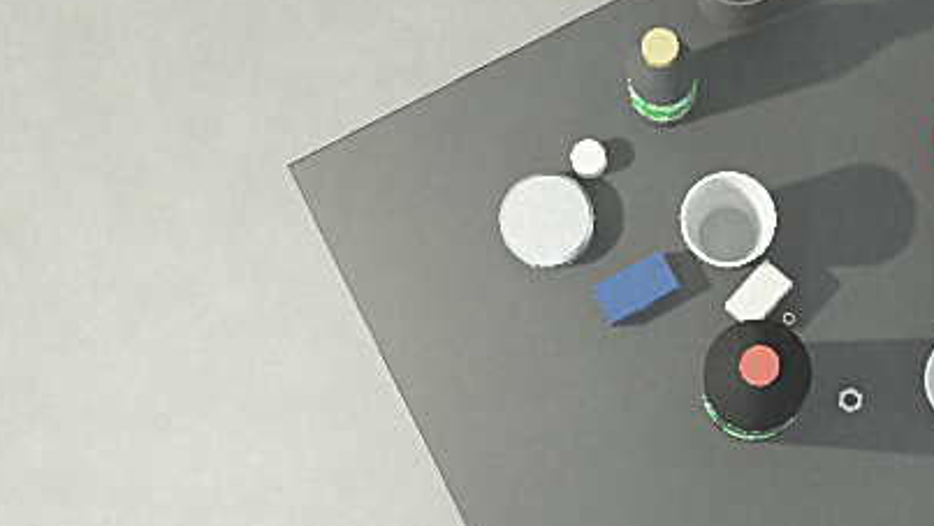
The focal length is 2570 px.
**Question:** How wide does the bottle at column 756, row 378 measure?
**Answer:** About 0.08 m.

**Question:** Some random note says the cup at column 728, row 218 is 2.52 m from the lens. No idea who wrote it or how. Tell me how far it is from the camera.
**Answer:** About 2.34 m.

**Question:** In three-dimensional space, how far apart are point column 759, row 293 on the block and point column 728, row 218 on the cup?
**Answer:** About 0.09 m.

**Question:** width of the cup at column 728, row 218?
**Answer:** About 0.08 m.

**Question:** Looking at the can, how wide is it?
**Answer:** About 0.08 m.

